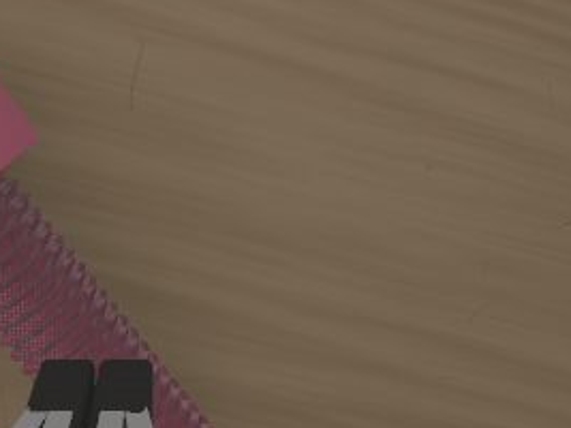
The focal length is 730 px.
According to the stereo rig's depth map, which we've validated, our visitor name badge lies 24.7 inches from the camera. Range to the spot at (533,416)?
Roughly 6.5 inches.

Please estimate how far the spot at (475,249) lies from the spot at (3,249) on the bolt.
~3.5 inches

